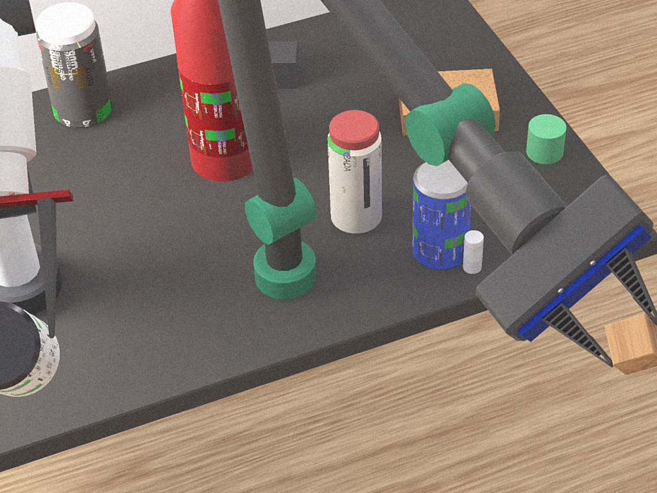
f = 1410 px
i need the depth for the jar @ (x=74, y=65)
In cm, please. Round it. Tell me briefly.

Its depth is about 177cm.

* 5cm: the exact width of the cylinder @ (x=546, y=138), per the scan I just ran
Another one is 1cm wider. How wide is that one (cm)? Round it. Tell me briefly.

It works out to 6cm.

